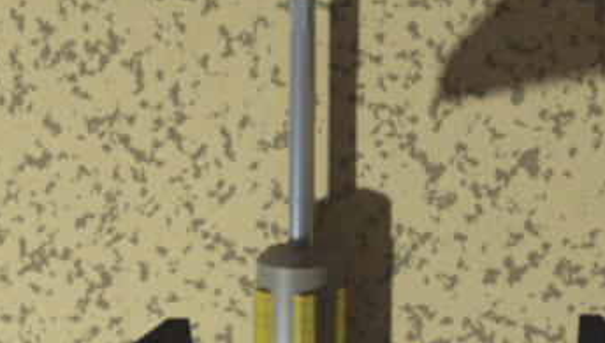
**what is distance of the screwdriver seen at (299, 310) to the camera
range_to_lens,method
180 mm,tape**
180 mm

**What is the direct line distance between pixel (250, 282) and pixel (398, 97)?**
53 mm

